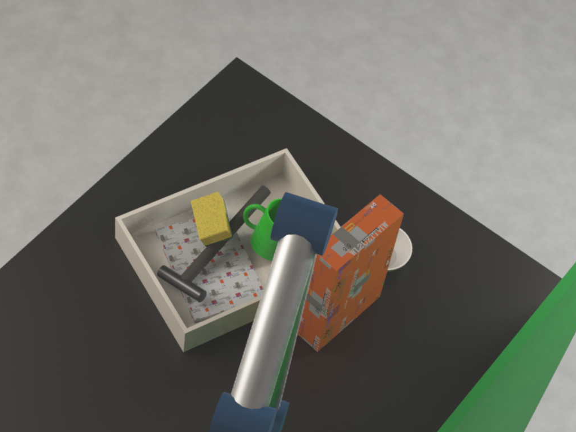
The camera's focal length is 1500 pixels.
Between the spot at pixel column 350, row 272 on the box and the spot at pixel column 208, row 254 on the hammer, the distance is 0.36 metres.
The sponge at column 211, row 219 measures 0.07 metres across.
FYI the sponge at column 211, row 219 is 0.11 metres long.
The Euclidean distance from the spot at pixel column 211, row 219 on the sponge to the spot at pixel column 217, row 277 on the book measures 0.13 metres.
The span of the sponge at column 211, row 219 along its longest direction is 0.11 metres.
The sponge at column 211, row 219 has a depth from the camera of 3.3 metres.
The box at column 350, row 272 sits 3.07 metres from the camera.
